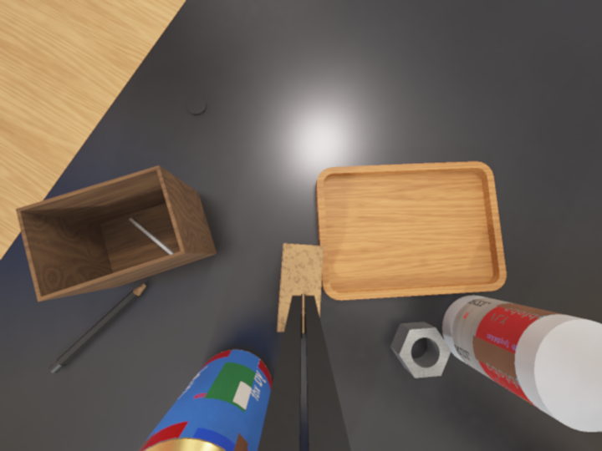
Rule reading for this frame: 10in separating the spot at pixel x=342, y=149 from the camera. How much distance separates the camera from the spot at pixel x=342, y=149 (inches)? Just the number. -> 10
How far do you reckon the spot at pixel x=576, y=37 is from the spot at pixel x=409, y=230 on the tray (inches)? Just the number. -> 11
